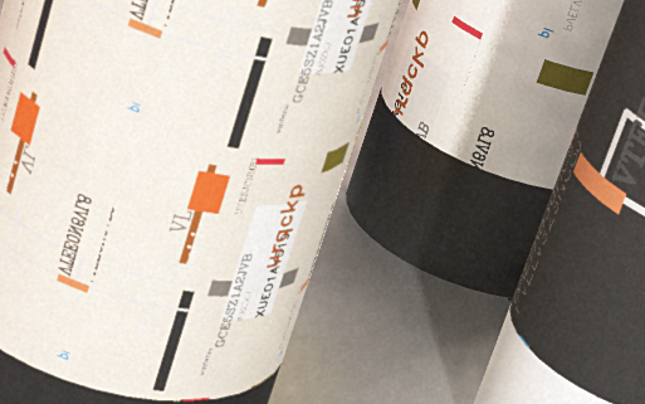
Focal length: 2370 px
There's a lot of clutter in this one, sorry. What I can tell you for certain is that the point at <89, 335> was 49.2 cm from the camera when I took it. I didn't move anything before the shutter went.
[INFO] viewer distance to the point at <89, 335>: 49.2 cm
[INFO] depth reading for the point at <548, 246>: 56.7 cm
